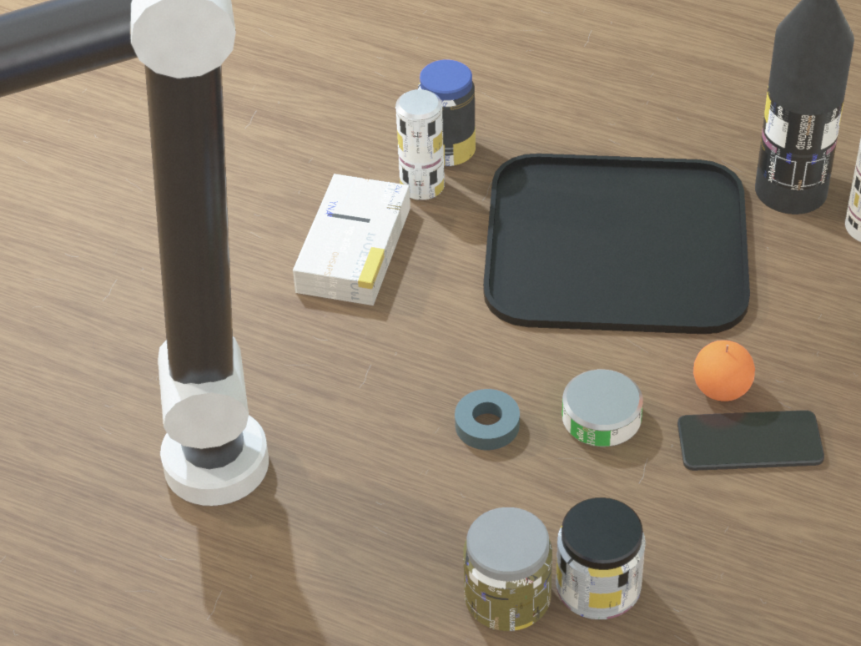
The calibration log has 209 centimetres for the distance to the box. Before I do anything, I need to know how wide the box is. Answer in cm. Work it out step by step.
Distance from the camera = 209.0 cm (as stated)
Endpoints: (313, 224), (392, 254)
Size in the image = sqrt((392 - 313)^2 + (254 - 224)^2) = 85 px
Focal length ≈ 1820 px
True size = distance from the camera * size in the image / focal length = 209.0 * 85 / 1820 = 9.8 cm
